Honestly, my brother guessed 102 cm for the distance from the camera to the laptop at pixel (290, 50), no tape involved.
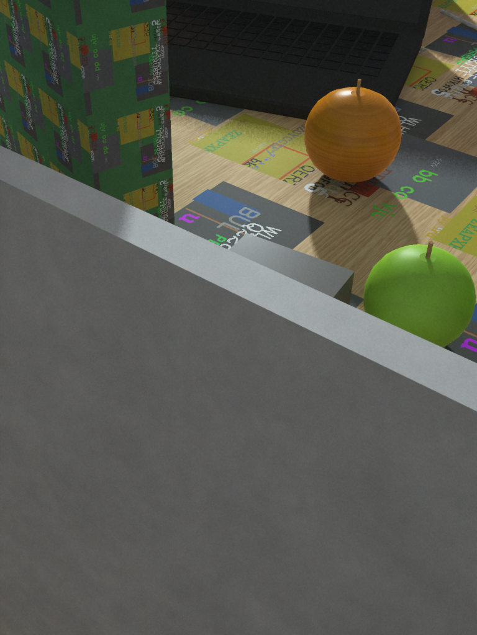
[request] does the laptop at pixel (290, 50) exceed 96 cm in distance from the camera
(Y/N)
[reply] N.
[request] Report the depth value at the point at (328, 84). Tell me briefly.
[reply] 70 cm.
